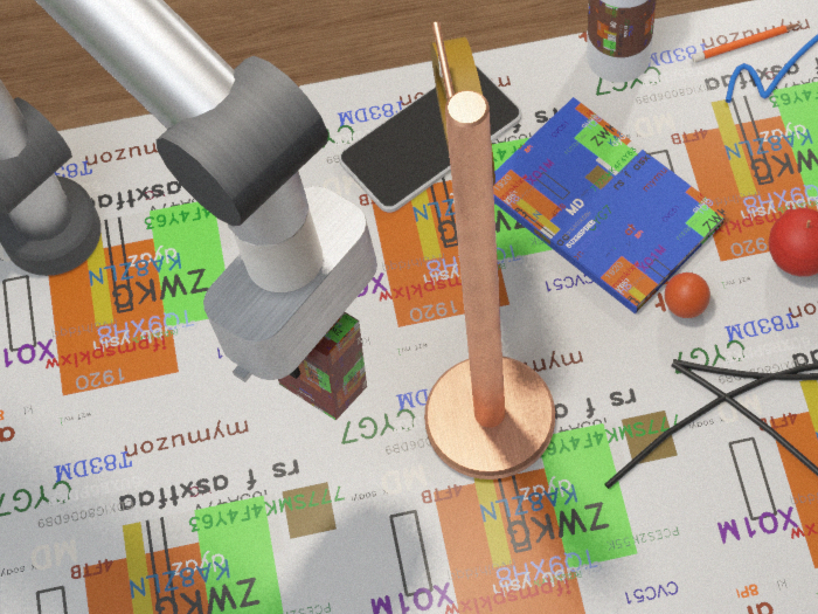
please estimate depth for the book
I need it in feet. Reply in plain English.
I'd estimate 5 ft.
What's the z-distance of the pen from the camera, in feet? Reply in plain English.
It's roughly 5.3 ft from the lens.
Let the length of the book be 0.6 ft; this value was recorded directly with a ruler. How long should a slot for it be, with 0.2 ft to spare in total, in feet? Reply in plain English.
Going by the figure you gave, it's 0.8 ft.
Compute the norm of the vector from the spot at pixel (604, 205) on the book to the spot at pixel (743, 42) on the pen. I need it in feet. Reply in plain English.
It comes to 0.7 ft.
